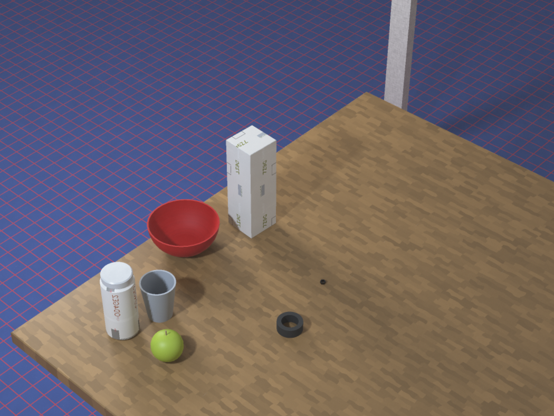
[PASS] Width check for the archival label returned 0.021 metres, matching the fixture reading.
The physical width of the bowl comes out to 0.14 metres.
